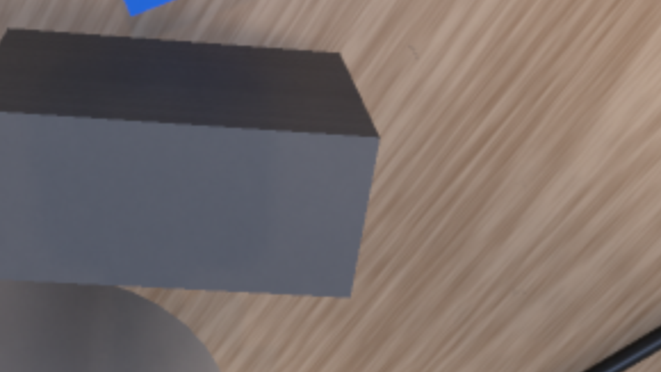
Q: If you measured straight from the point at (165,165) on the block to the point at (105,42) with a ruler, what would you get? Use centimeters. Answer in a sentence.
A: The point at (165,165) on the block and the point at (105,42) are 4.6 centimeters apart.
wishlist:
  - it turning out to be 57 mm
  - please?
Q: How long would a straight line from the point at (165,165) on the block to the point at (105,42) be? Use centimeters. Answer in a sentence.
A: Measured point to point, the point at (165,165) on the block and the point at (105,42) are 4.6 centimeters apart.
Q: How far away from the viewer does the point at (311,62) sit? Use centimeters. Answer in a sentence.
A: The range from the camera to the point at (311,62) is 19.7 centimeters.
